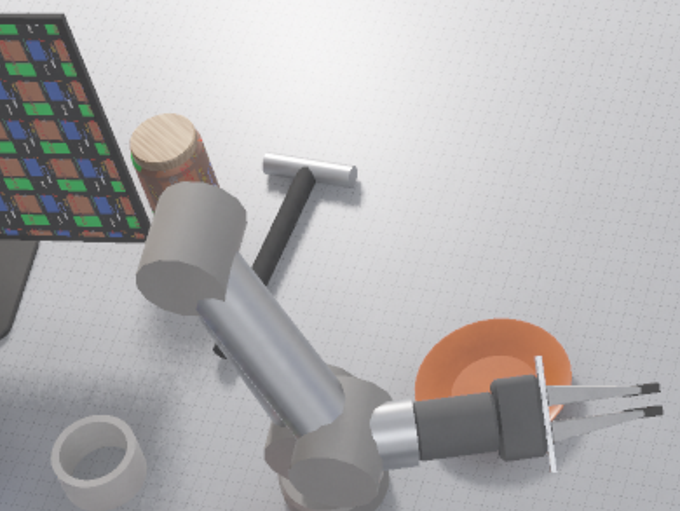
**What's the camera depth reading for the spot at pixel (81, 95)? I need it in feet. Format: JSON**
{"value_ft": 8.8}

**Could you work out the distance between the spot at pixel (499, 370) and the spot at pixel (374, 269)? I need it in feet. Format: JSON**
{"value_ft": 0.7}

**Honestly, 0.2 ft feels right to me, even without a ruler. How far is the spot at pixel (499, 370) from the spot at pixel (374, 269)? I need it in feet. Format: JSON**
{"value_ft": 0.7}

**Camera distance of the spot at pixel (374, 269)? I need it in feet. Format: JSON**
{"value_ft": 9.5}

